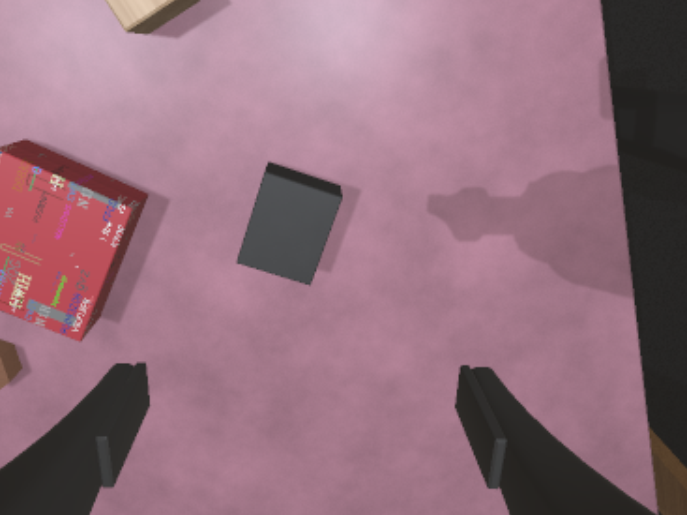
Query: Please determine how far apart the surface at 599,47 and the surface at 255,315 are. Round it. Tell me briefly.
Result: Around 31 cm.
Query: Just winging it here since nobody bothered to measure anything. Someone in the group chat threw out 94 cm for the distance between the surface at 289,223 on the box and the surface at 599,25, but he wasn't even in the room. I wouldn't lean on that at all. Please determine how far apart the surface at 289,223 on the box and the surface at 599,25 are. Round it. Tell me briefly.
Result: My estimate is 24 cm.
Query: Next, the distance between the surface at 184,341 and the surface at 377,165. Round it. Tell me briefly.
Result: They're about 20 cm apart.
